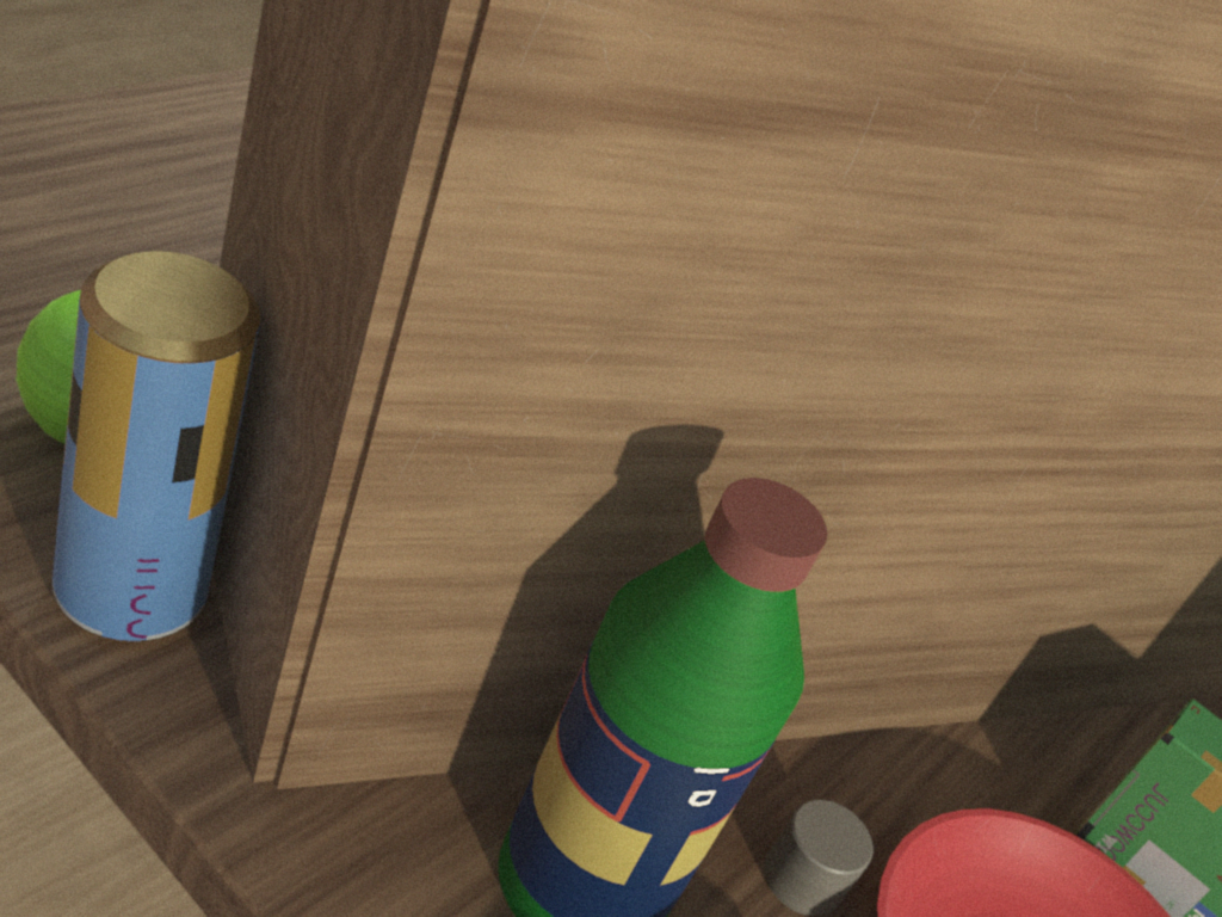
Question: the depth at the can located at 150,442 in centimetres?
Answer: approx. 43.7 centimeters

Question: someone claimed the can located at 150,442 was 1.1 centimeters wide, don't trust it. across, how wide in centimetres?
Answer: approx. 5.2 centimeters

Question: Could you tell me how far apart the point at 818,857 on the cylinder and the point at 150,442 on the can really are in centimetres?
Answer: approx. 25.8 centimeters

